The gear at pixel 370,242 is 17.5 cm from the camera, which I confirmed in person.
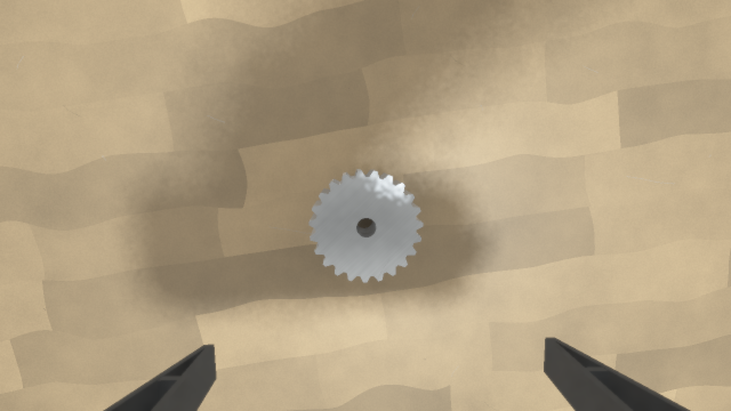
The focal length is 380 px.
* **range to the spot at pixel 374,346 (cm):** 20.6
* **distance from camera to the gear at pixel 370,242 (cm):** 17.5
